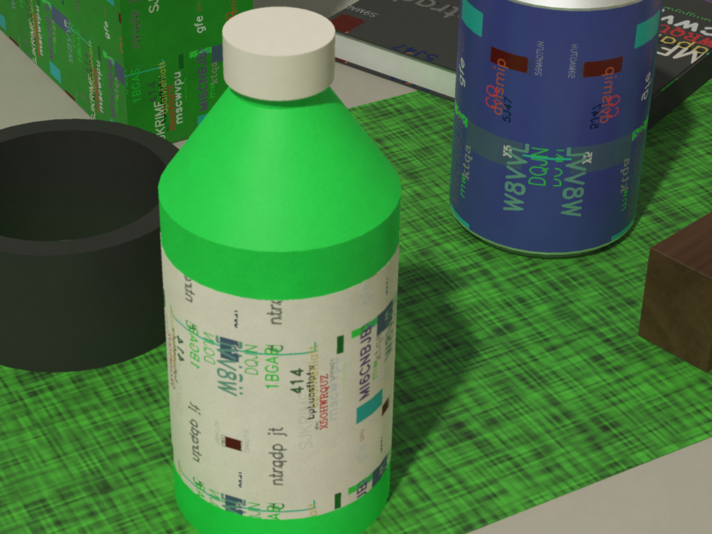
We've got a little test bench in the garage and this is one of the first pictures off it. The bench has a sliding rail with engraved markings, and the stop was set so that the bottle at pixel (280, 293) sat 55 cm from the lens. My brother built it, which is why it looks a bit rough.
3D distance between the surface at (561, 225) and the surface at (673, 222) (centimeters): 7
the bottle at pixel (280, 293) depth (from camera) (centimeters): 55
